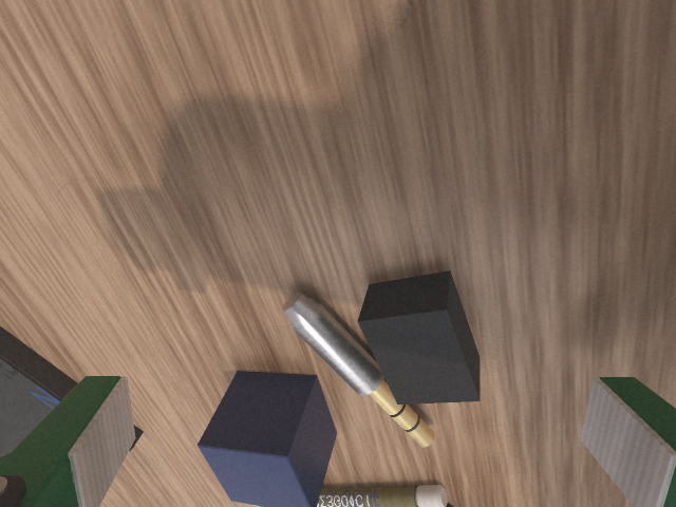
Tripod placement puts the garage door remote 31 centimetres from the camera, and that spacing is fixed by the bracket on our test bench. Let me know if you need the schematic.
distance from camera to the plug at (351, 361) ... 13.2 centimetres
